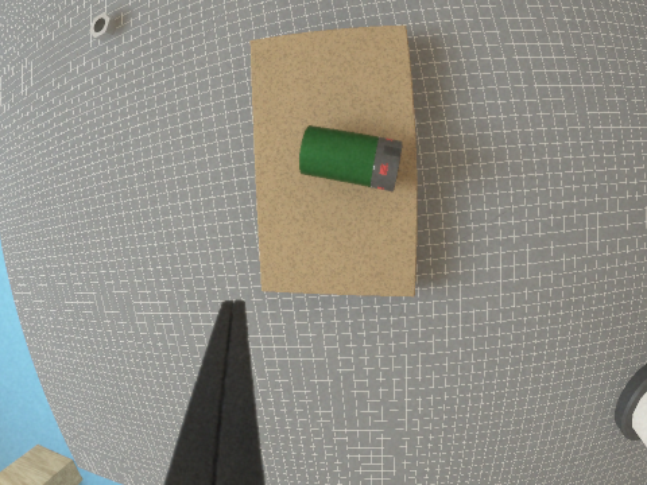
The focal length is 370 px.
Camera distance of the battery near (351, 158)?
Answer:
roughly 21.4 cm
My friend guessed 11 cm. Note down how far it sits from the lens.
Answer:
roughly 21.4 cm
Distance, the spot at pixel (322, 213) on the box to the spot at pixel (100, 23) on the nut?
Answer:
roughly 30.6 cm
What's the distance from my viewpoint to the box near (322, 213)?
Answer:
roughly 25.7 cm
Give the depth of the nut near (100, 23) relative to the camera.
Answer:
roughly 27.8 cm
